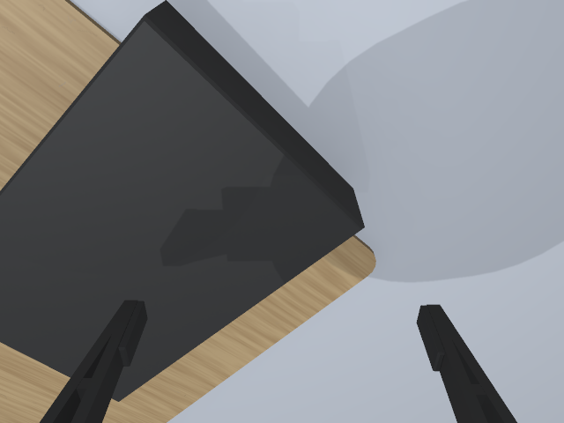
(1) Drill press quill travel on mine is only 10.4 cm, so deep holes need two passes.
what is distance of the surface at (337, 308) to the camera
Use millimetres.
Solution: 180 millimeters.
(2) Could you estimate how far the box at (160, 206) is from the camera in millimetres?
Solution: 121 millimeters.
